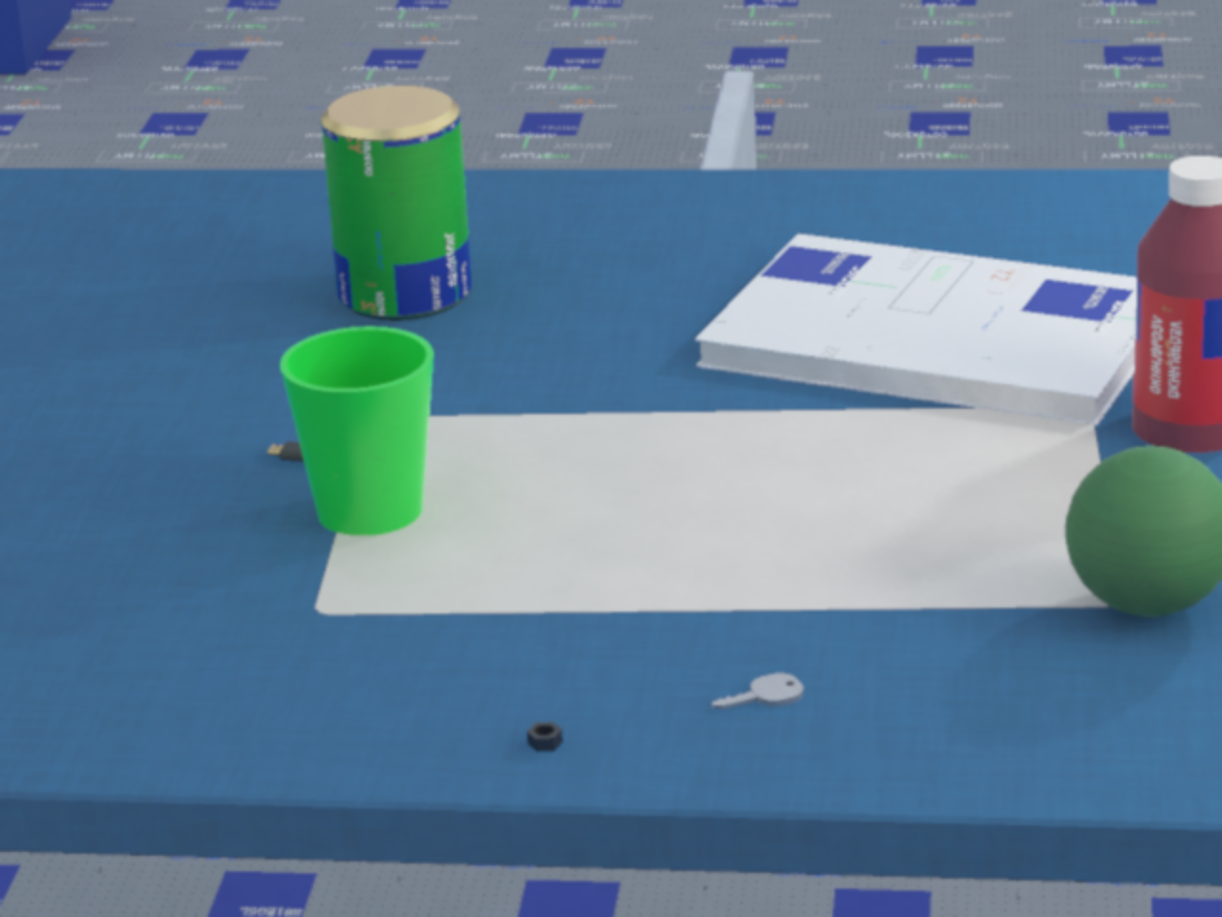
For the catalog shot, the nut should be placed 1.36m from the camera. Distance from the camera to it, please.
about 1.33m
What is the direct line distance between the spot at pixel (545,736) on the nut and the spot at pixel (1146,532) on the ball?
about 0.27m
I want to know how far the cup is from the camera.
about 1.47m
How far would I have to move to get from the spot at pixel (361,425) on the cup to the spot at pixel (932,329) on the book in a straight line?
about 0.34m
